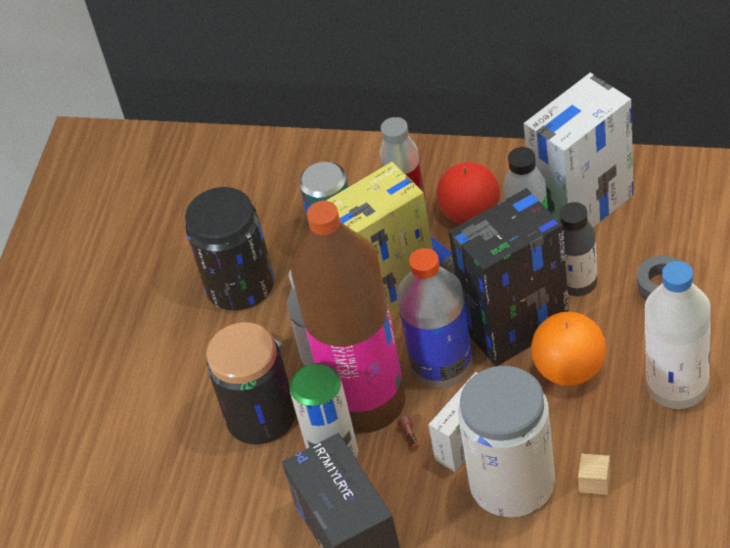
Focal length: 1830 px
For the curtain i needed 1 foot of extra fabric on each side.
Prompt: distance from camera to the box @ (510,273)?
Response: Somewhere near 6.2 feet.

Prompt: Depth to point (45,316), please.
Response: Around 7 feet.

